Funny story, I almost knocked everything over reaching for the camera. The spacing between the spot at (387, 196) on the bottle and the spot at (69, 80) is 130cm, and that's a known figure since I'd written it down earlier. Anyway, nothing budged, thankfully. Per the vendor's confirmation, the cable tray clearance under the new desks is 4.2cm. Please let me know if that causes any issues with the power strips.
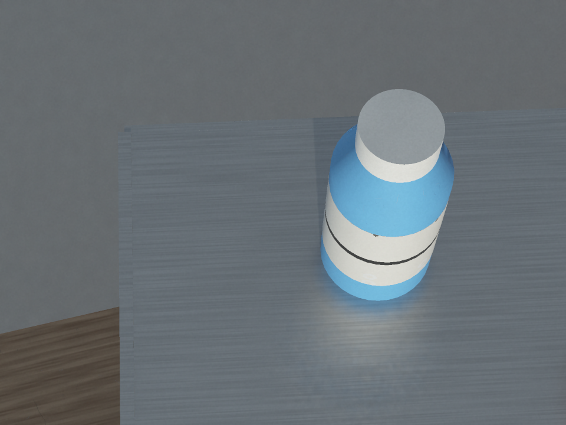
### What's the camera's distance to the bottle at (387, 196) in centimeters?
41 cm from the camera.

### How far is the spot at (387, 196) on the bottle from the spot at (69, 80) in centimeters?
Straight line: 130 cm.

